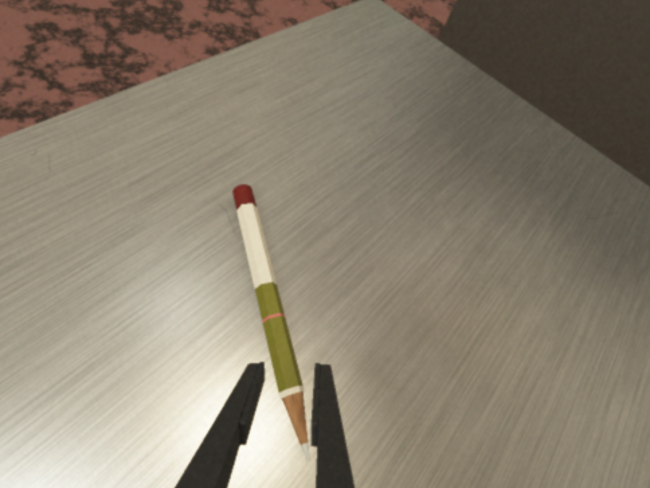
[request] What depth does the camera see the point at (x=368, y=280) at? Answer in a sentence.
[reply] Relative to the camera, the point at (x=368, y=280) sits at a depth of 192 mm.
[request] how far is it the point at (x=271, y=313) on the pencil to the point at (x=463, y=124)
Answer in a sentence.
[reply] Between the point at (x=271, y=313) on the pencil and the point at (x=463, y=124), the distance is 199 mm.
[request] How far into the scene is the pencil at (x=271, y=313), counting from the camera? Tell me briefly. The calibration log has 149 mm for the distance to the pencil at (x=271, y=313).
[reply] The depth at the pencil at (x=271, y=313) is 149 mm.
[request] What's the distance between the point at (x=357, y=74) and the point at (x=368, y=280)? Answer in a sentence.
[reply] As the crow flies, the point at (x=357, y=74) to the point at (x=368, y=280) is 148 mm.
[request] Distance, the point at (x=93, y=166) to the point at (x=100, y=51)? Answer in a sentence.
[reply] A string stretched from the point at (x=93, y=166) to the point at (x=100, y=51) would measure 1401 mm.
